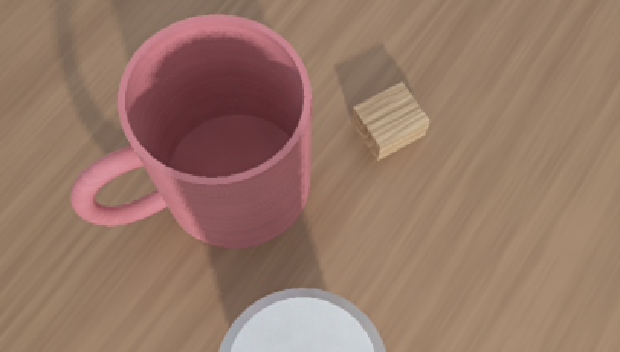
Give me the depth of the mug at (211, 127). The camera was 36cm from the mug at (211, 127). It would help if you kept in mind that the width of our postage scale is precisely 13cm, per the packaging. 36cm.
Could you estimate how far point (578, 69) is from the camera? About 38.2cm.
